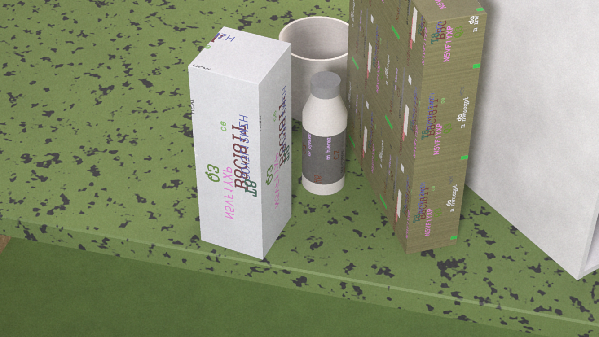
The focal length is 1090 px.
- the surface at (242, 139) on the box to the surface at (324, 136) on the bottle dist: 14cm
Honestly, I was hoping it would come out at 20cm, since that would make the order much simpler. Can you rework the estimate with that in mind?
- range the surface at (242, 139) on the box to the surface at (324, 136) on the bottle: 14cm
